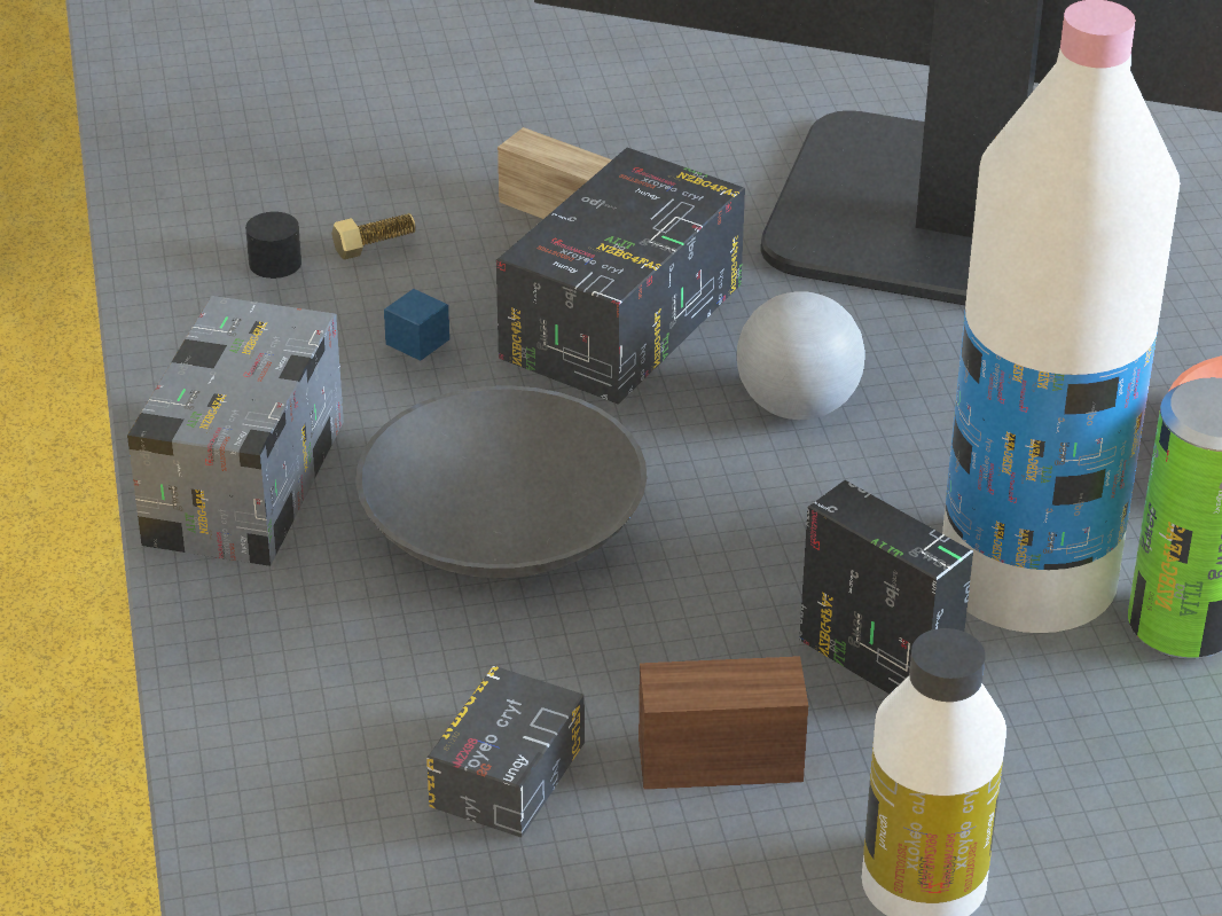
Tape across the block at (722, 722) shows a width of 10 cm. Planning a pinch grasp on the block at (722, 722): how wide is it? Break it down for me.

Actual span = 10.0 cm (given)
Answer: 10.0 cm
